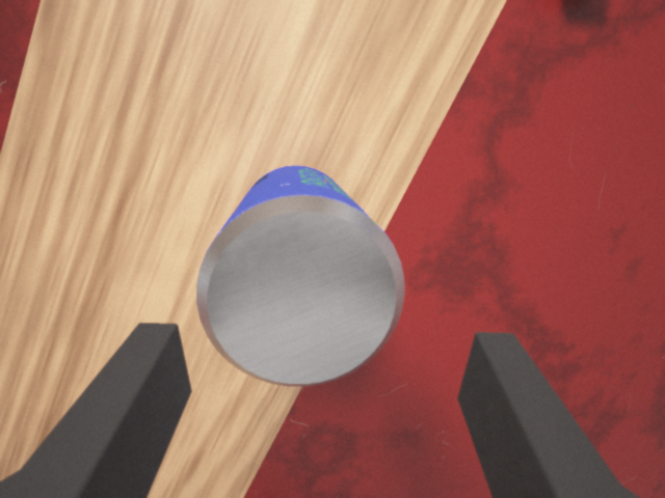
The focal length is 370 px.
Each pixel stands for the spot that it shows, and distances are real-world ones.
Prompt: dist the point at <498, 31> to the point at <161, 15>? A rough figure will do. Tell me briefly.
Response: Straight-line distance, the point at <498, 31> to the point at <161, 15>: 0.18m.

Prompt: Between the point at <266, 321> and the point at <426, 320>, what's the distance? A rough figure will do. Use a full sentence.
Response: As the crow flies, the point at <266, 321> to the point at <426, 320> is 0.17m.

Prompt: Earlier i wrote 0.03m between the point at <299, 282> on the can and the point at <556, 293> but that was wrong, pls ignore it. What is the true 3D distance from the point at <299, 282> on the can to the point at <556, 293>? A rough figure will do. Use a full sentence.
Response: Measured point to point, the point at <299, 282> on the can and the point at <556, 293> are 0.23m apart.

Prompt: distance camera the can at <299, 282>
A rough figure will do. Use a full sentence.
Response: The distance between the lens and the can at <299, 282> is 0.11m.

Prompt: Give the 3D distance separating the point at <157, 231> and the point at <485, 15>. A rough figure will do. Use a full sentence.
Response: The 3D distance between the point at <157, 231> and the point at <485, 15> comes to 0.23m.

